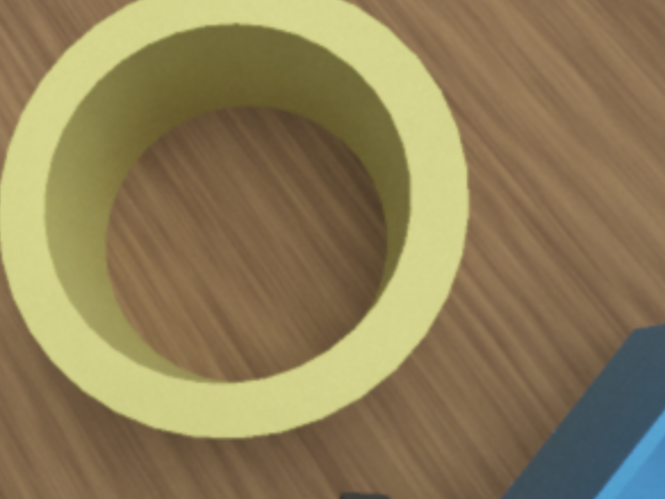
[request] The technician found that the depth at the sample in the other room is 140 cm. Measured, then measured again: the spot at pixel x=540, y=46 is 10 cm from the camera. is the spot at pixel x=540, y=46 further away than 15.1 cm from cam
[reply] no
